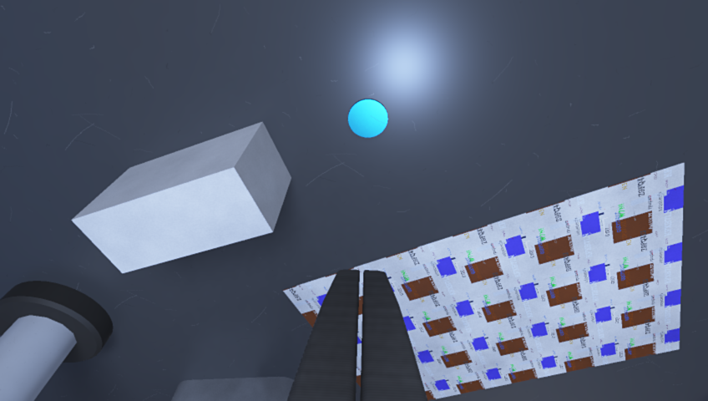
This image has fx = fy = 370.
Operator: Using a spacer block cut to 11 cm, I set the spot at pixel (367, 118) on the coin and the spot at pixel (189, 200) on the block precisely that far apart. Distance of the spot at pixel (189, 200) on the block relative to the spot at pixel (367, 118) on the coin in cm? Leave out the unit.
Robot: 11
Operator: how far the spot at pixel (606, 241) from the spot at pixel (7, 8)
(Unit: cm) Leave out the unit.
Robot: 40
